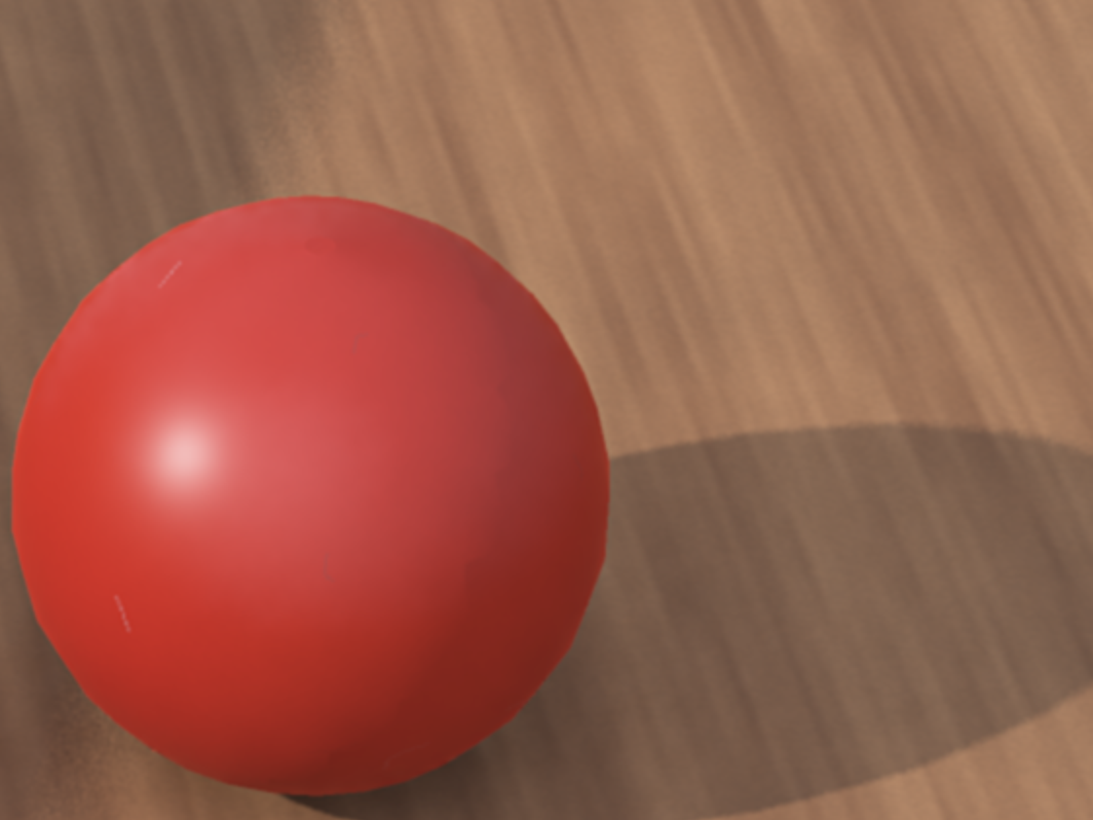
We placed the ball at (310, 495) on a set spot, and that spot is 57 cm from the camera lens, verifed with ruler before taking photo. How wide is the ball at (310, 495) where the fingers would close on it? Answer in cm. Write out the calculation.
Distance ≈ 57.0 cm (given)
Edge pixels: (12, 494), (608, 494)
Apparent span = 608 - 12 = 596 px
Focal length ≈ 6520 px
Actual span = distance × apparent span / focal length = 57.0 × 596 / 6520 = 5.2 cm
